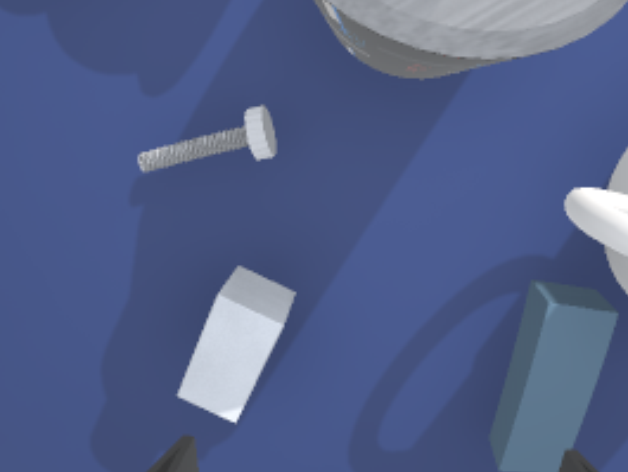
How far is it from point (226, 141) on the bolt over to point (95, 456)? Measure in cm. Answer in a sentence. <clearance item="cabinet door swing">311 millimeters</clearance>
Taking depth into account, point (226, 141) on the bolt and point (95, 456) are 18.2cm apart.

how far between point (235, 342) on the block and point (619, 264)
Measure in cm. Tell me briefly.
Straight-line distance, point (235, 342) on the block to point (619, 264): 15cm.

